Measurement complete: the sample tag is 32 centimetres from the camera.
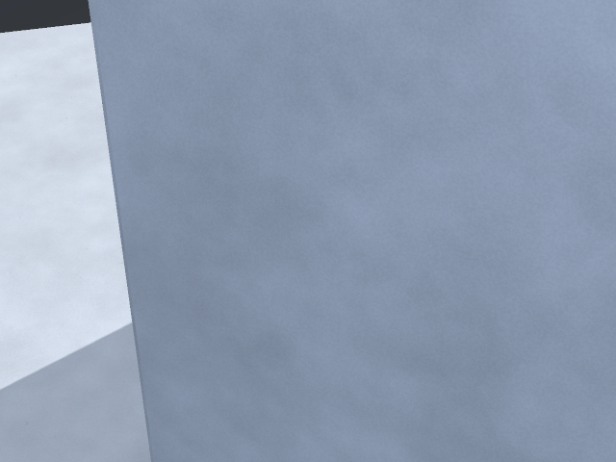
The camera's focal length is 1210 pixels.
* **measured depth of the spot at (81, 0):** 270.2 centimetres.
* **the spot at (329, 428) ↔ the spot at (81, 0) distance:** 241.2 centimetres.
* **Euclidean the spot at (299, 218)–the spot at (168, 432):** 13.8 centimetres.
